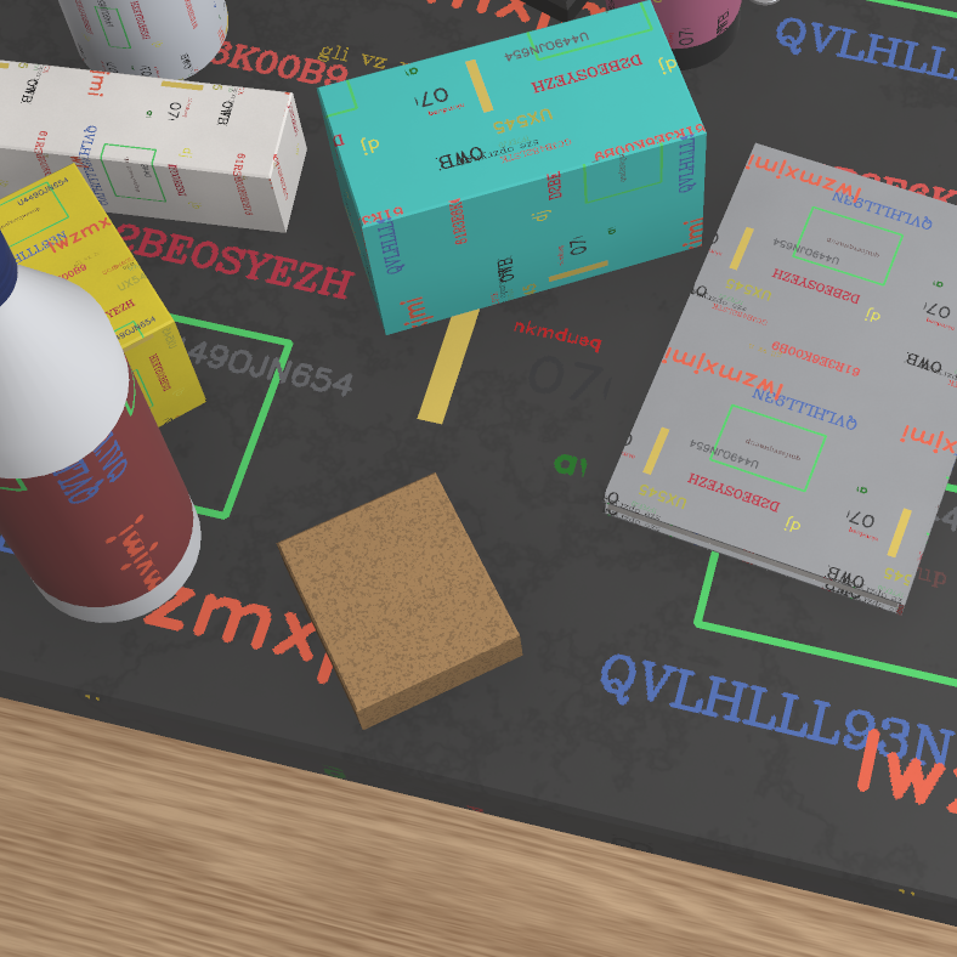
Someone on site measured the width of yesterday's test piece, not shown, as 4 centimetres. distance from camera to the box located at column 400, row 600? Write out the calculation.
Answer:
Actual size ≈ 6.4 cm
Edges: (318, 637), (480, 561)
Apparent size = √((480 − 318)² + (637 − 561)²) = 179 px
Focal length ≈ 2070 px
Depth = focal length × actual size / apparent size = 2070 × 6.4 / 179 = 74.0 cm
